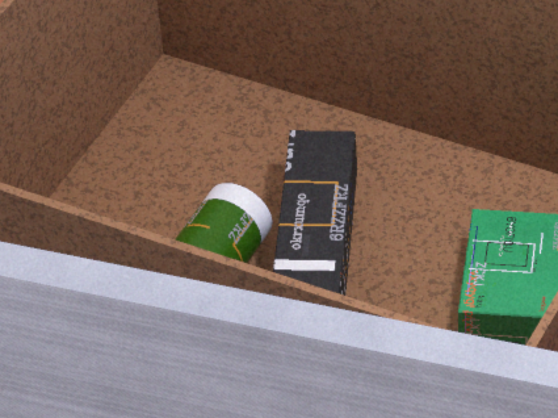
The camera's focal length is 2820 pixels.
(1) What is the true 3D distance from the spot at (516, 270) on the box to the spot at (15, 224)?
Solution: Around 0.31 m, point to point.
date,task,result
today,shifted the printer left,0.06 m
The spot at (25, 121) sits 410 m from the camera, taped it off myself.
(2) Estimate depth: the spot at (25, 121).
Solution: It looks closer to 1.74 m, so I'd double-check that 410 m.
